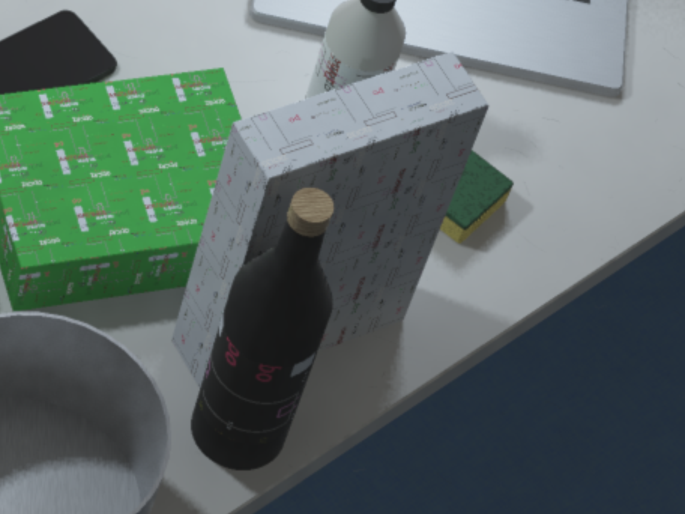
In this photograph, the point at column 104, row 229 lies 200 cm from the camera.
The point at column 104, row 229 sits 200 cm from the camera.
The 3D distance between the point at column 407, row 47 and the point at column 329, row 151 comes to 41 cm.
